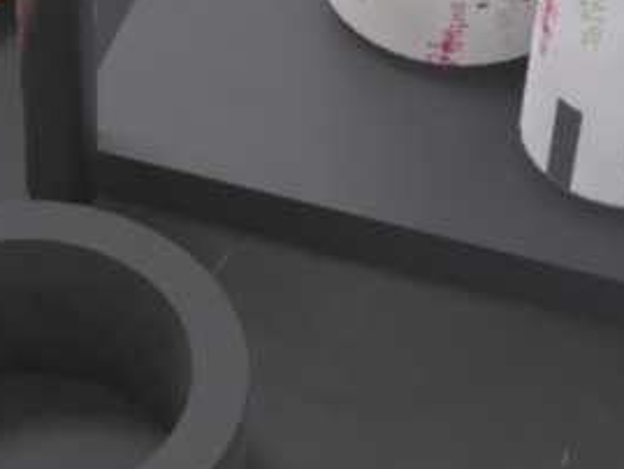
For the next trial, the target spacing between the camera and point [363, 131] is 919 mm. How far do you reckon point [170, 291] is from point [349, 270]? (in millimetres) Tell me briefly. A string stretched from point [170, 291] to point [349, 270] would measure 83 mm.
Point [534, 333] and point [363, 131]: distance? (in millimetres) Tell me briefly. A string stretched from point [534, 333] to point [363, 131] would measure 69 mm.
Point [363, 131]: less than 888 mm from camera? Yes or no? yes
